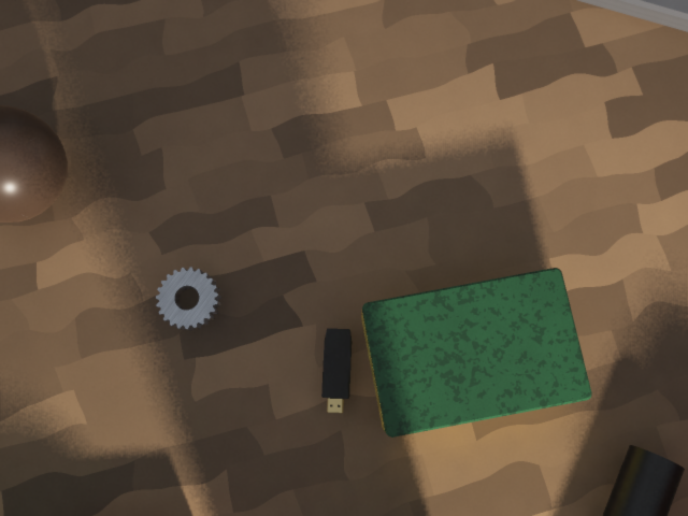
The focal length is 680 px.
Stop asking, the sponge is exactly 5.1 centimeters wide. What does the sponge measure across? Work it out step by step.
Actual size ≈ 5.1 cm (from the question)
There's nothing to calculate: the width is 5.1 cm.
